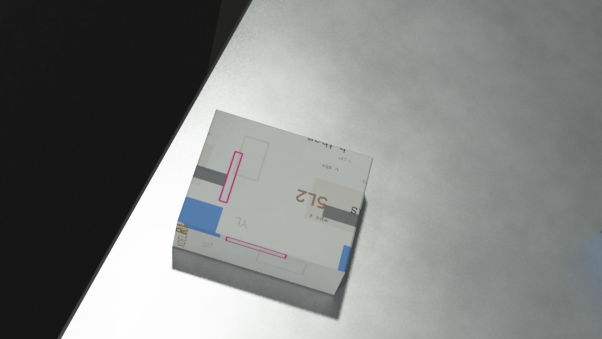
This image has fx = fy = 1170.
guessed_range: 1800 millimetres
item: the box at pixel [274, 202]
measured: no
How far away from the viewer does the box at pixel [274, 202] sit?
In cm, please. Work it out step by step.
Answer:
Physical size: about 8.3 cm
Edge pixels: (192, 176), (356, 227)
Apparent size = sqrt((356 - 192)^2 + (227 - 176)^2) = 172 px
Distance = focal length * physical size / apparent size = 1170 * 8.3 / 172 = 56.5 cm
